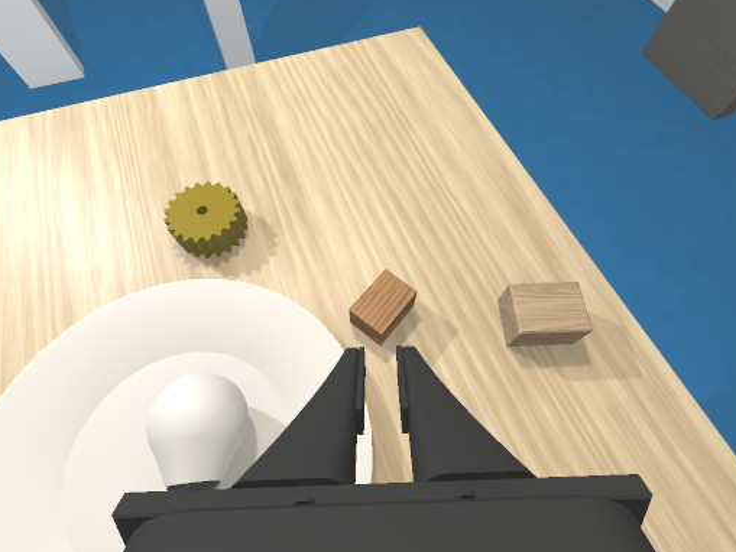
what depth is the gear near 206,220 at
290 mm

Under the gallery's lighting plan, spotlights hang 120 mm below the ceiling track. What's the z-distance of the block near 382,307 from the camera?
259 mm

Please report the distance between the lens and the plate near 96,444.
244 mm

